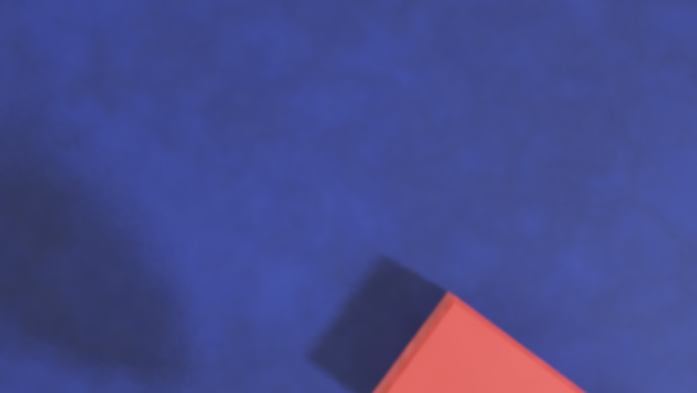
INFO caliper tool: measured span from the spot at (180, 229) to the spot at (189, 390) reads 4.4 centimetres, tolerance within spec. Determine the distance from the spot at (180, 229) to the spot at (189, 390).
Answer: 4.4 centimetres
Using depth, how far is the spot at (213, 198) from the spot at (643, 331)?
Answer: ~12.4 centimetres
